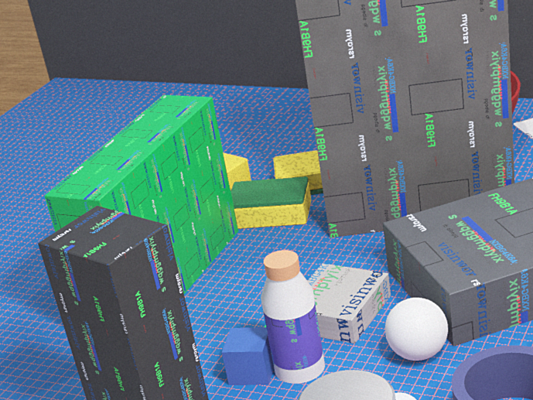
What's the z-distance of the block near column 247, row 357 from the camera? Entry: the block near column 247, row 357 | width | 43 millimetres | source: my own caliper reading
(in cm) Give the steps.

Physical span = 4.3 cm (from the question)
Endpoints: (223, 357), (271, 355)
Span in the image = √((271 − 223)² + (357 − 355)²) = 48 px
Focal length ≈ 1110 px
Depth = focal length × physical span / span in the image = 1110 × 4.3 / 48 = 99.4 cm
